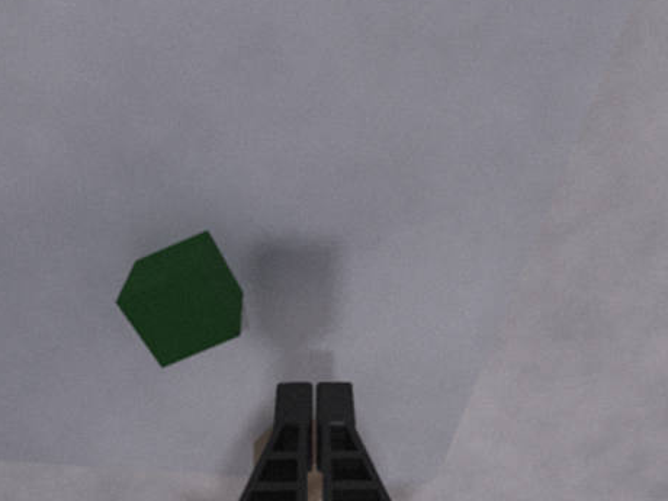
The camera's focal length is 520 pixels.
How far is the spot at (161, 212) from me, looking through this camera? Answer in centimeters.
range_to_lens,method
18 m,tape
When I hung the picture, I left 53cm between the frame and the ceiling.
It looks closer to 18cm, so I'd double-check that 18 m.
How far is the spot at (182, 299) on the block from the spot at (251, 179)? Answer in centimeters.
5cm
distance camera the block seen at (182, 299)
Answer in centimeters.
17cm
